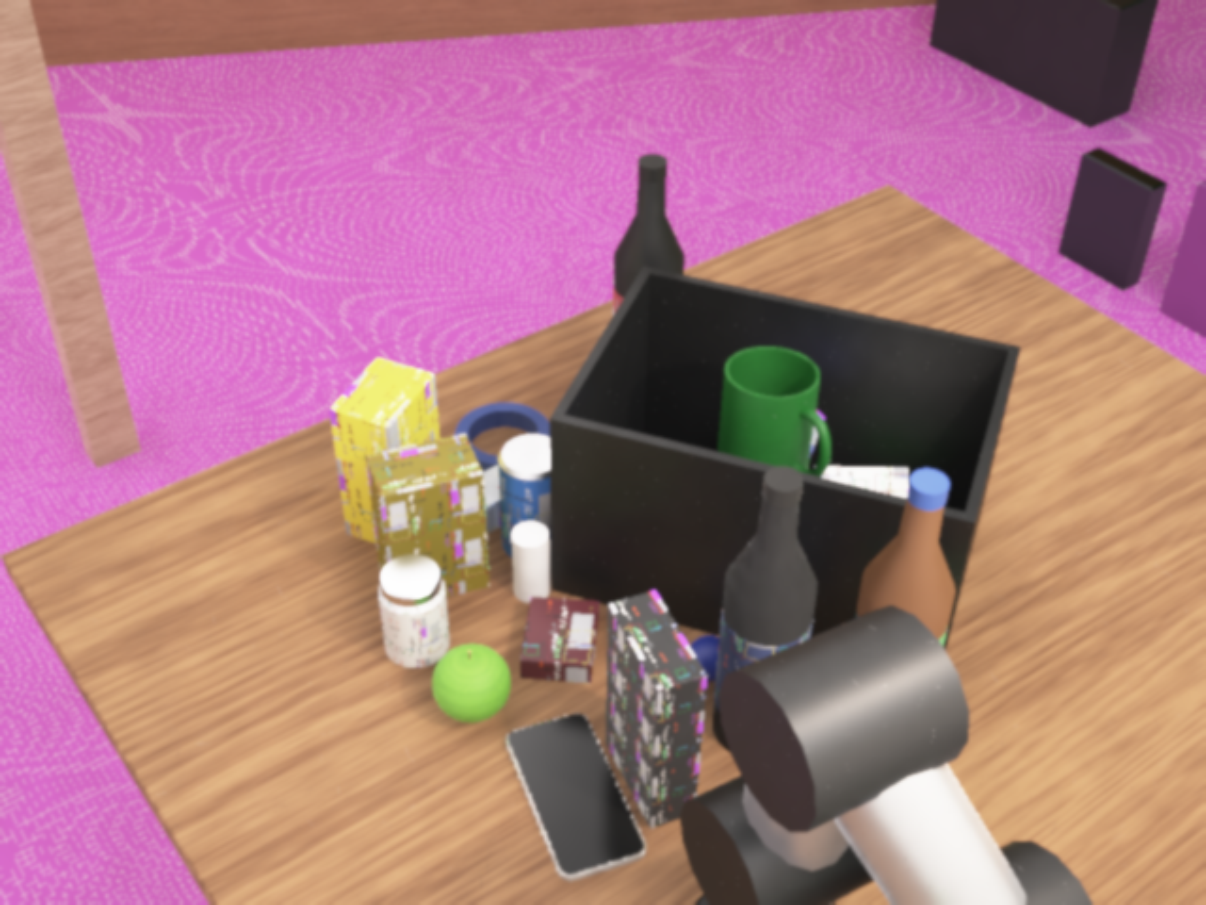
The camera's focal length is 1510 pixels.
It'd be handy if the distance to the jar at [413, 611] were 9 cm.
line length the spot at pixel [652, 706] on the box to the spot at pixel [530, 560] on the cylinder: 29 cm
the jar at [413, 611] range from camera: 136 cm
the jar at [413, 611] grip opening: 6 cm
